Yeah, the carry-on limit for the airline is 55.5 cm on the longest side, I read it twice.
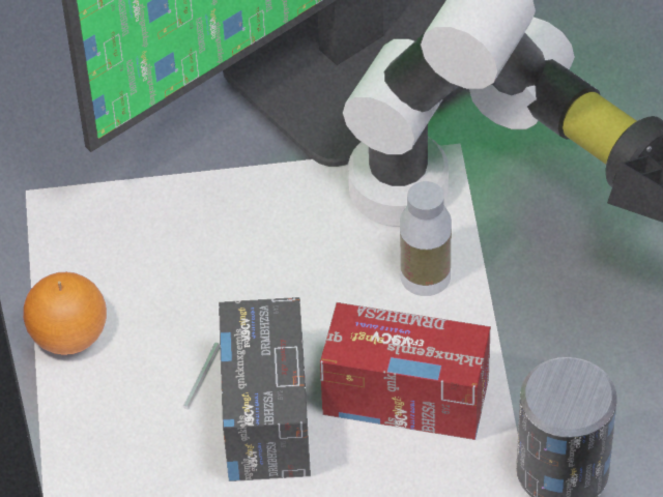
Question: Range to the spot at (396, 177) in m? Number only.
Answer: 2.17

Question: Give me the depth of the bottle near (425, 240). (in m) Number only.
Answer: 2.09

